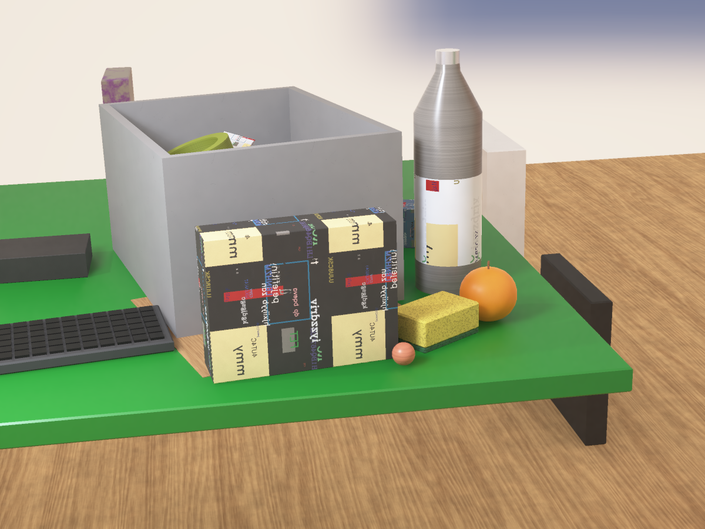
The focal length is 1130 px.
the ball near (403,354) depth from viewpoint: 4.1 feet
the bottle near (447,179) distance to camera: 4.7 feet
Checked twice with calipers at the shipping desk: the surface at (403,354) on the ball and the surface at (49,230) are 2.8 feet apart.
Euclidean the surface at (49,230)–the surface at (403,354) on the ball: 2.8 feet
